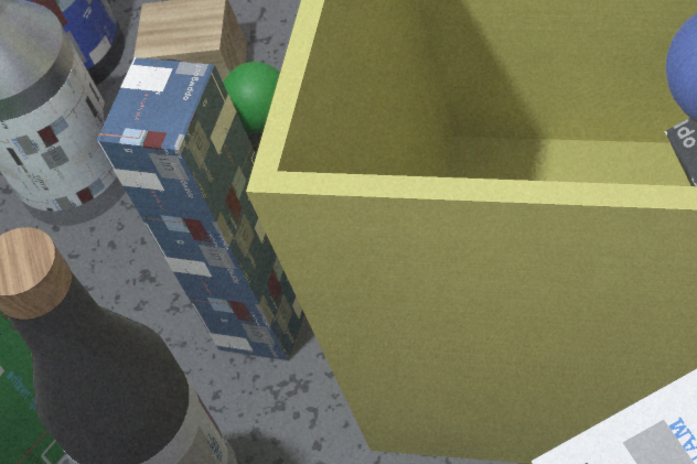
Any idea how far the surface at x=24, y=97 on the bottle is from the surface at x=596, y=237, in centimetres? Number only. 35.4
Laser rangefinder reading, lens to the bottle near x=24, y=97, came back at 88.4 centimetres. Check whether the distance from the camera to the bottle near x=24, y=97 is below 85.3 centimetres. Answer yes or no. No.
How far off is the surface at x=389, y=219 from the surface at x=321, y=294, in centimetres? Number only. 7.7
